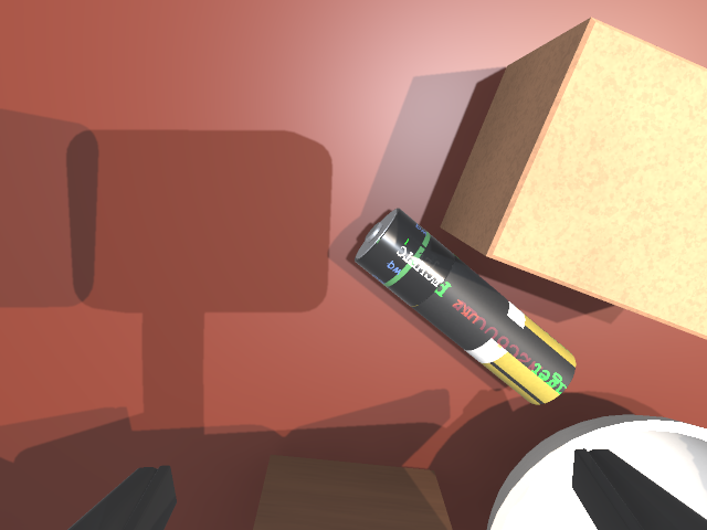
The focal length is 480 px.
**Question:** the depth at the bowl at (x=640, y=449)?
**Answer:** approx. 14.8 cm

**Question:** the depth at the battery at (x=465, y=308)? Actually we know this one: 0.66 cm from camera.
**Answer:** About 12.2 cm, going by the photo. Is 0.66 cm a typo?

